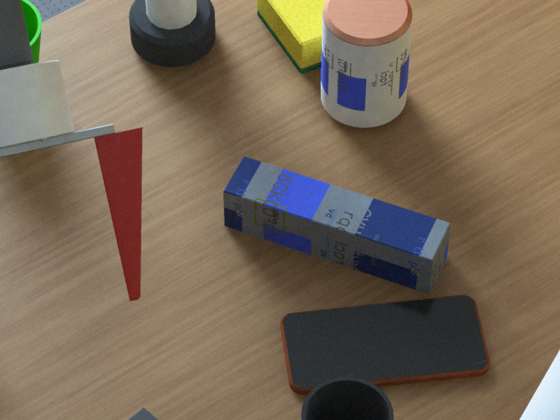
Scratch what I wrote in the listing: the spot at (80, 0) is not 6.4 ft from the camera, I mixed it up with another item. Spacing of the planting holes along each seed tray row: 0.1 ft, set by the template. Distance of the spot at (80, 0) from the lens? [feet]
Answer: 9.8 ft.
